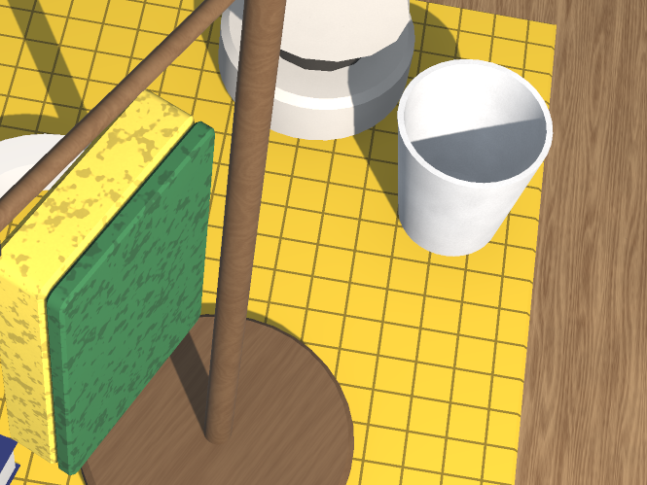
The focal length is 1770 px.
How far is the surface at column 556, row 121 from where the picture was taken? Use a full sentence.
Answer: The surface at column 556, row 121 is at a depth of 208.1 centimetres.
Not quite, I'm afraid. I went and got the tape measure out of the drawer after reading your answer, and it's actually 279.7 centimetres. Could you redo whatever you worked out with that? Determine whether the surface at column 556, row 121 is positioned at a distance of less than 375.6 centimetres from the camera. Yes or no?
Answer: yes
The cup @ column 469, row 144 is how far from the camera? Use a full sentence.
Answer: Measured from the camera, the cup @ column 469, row 144 is 120.1 centimetres away.
